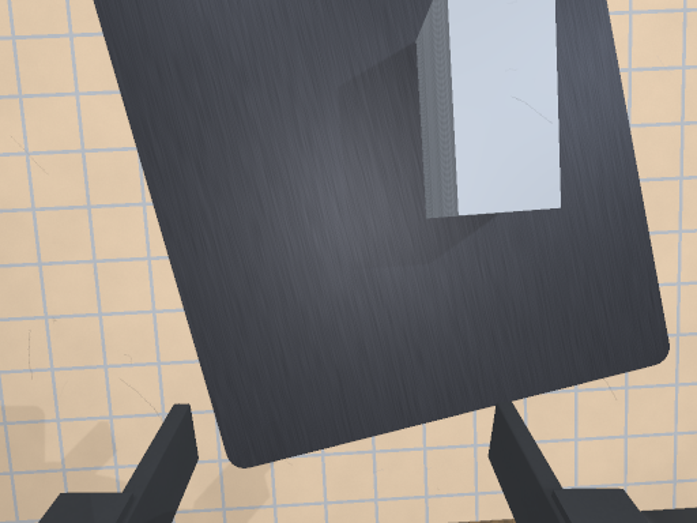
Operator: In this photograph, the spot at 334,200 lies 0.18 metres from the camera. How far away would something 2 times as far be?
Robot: That comes to 0.36 metres.
